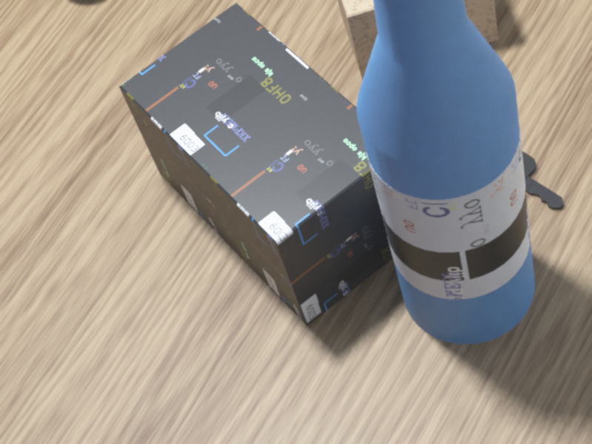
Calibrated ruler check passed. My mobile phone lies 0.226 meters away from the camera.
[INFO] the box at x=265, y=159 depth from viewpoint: 0.608 meters.
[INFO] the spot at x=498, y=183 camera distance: 0.531 meters.
